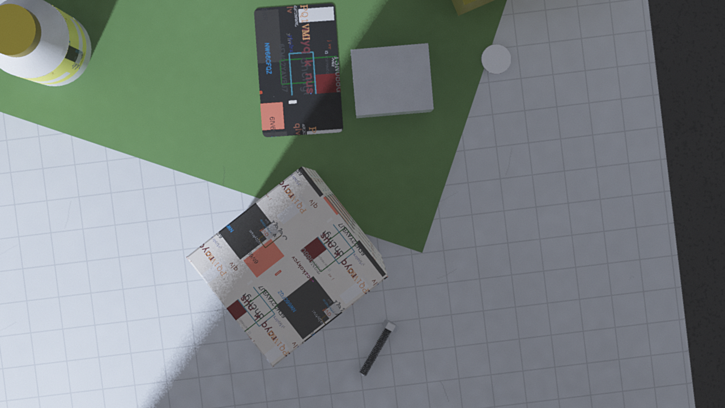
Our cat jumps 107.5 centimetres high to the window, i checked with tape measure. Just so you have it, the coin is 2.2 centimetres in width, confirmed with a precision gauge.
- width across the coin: 2.2 centimetres
